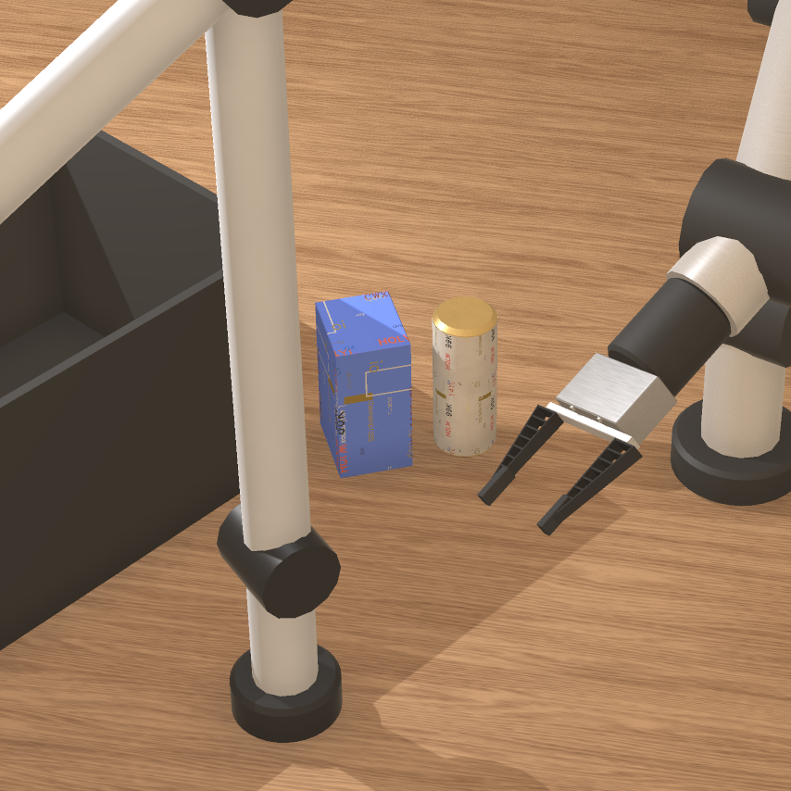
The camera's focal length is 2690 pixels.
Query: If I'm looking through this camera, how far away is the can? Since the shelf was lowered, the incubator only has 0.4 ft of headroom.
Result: roughly 7.2 ft
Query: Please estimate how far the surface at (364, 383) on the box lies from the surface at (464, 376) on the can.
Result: roughly 0.3 ft
